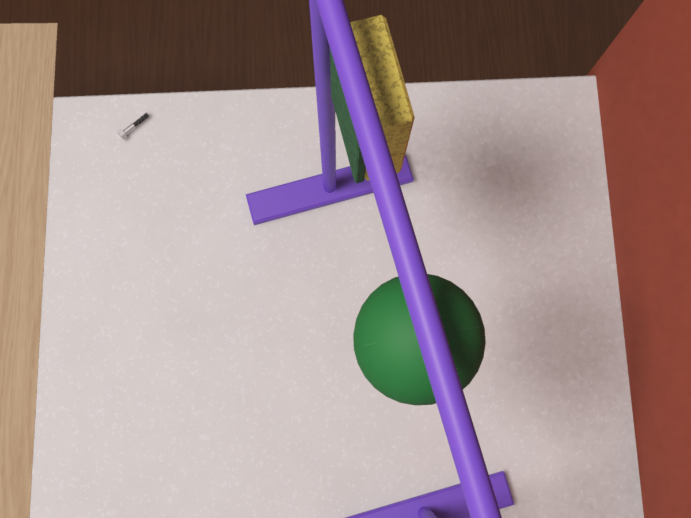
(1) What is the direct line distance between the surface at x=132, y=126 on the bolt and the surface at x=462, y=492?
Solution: Around 46.5 cm.
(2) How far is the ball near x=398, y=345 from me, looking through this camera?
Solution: Estimated at 36.6 cm.
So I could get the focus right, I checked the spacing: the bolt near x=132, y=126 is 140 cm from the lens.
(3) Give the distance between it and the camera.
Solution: It's 140 cm.
